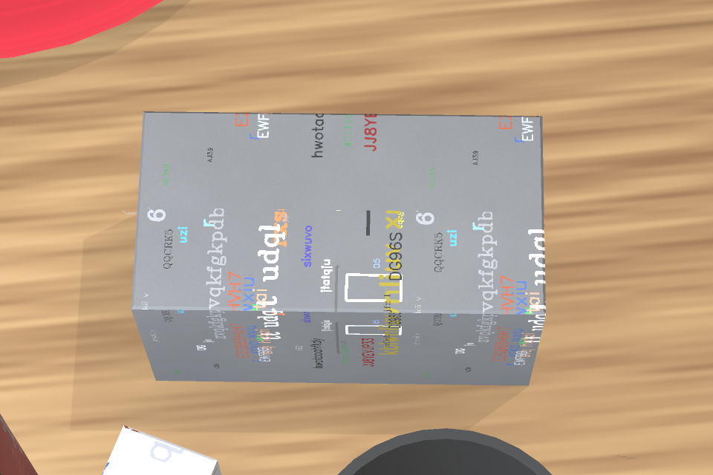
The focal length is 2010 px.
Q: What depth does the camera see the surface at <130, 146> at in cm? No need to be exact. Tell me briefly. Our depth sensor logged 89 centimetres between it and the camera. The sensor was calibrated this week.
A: The answer is 89 centimetres.
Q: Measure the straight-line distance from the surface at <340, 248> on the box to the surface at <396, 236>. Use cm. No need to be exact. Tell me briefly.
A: 2 centimetres
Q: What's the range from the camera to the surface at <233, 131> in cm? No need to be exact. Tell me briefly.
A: It's 79 centimetres away.
